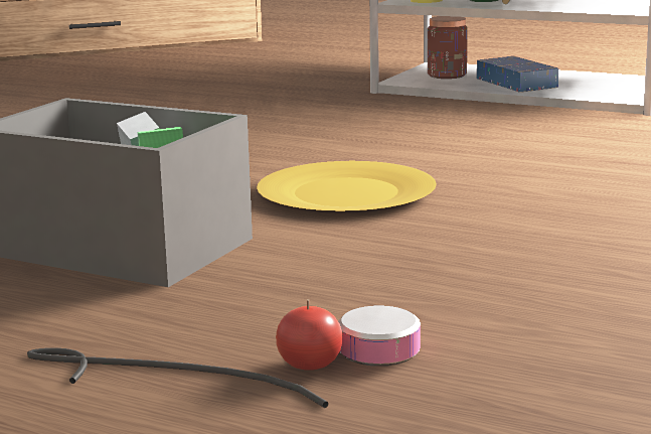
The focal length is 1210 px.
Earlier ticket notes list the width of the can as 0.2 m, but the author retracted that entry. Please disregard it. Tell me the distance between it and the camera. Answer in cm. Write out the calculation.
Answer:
True span ≈ 7.8 cm
Opposite edges: (342, 336), (419, 336)
Span in pixels = 419 − 342 = 77 px
Depth = focal length × true span ÷ span in pixels = 1210 × 7.8 ÷ 77 = 122.6 cm
